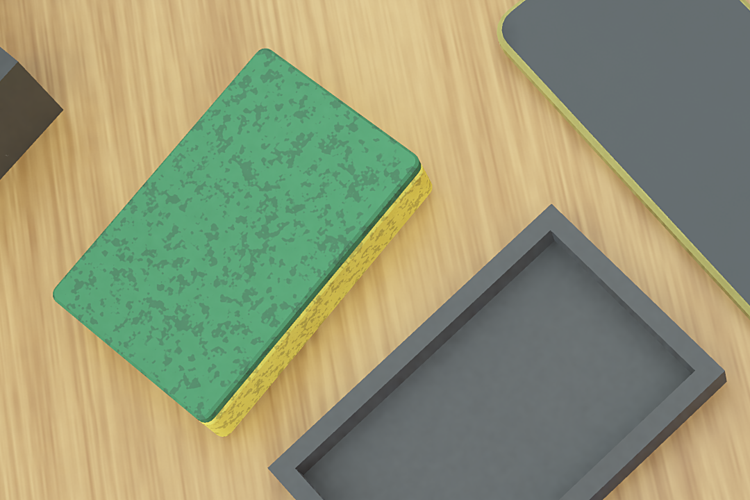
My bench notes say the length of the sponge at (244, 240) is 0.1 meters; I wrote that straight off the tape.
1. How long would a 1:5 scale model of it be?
0.02 meters
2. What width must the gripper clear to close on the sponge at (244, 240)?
0.068 meters
